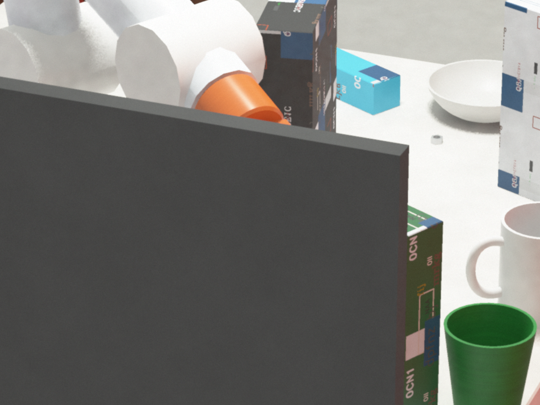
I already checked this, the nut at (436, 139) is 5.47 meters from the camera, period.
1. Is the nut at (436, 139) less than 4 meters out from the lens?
No.
